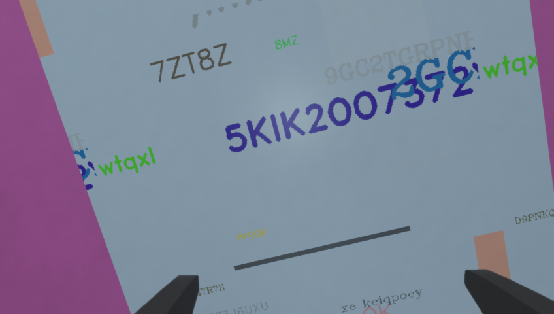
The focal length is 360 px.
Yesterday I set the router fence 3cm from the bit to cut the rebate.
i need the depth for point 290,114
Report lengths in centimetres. 16.2 cm or so.
